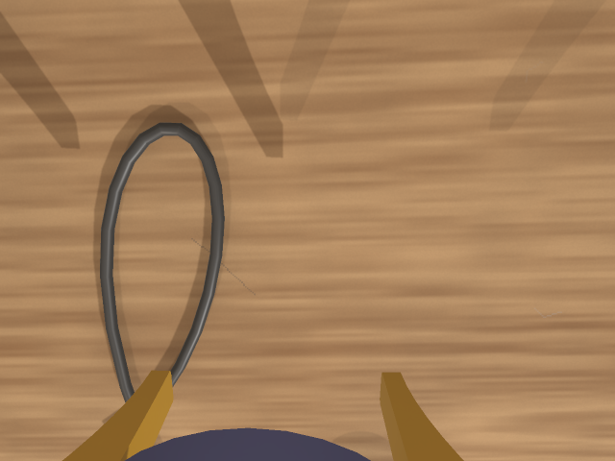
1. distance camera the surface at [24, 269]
18.9 cm
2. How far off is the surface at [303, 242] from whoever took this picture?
18.2 cm
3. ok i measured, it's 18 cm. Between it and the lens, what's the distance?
18 cm
